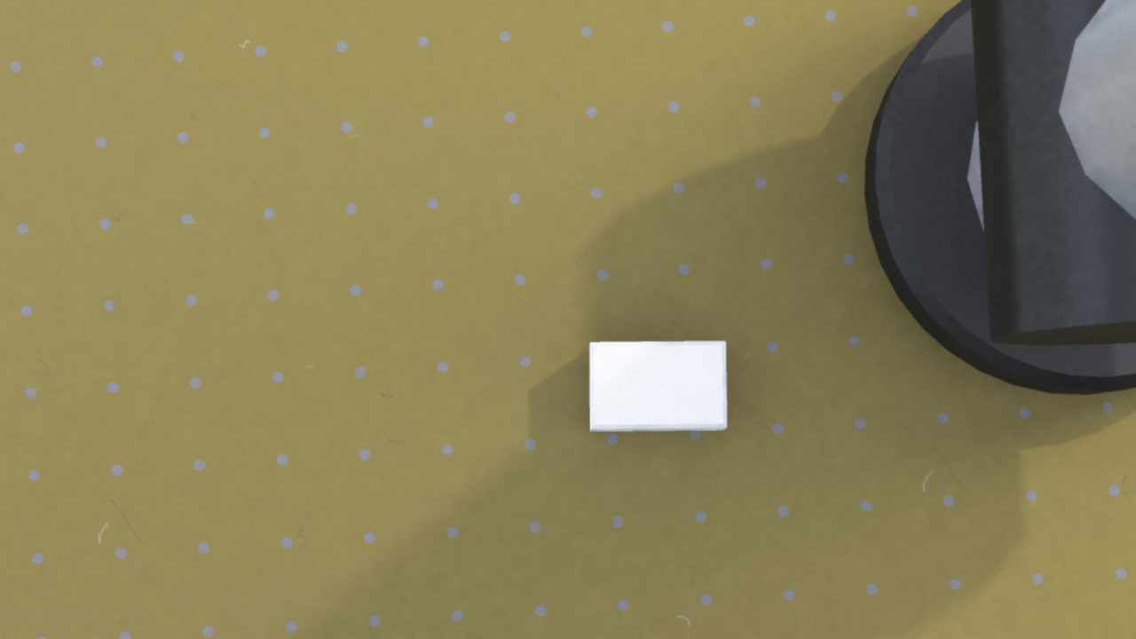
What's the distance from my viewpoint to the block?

The camera is 72.6 centimeters from the block.

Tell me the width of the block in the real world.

Something like 2.7 centimeters.

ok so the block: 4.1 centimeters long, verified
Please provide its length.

No need to estimate: it's 4.1 centimeters.

